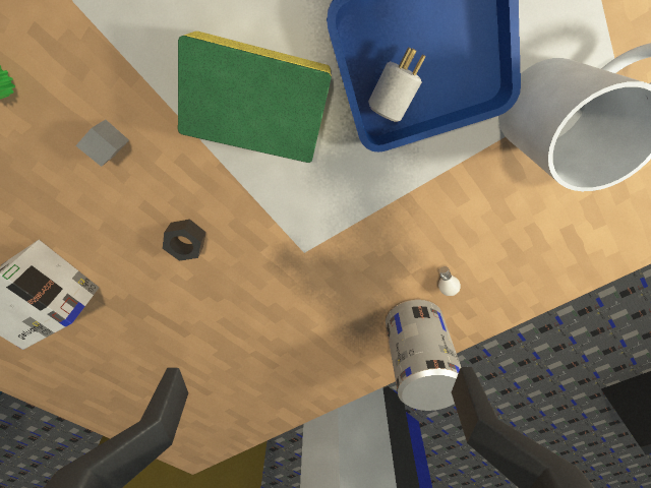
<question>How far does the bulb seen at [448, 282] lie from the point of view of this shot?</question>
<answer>0.424 m</answer>
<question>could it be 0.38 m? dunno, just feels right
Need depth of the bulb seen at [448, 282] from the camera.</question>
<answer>0.424 m</answer>
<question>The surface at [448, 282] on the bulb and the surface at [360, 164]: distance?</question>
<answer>0.174 m</answer>
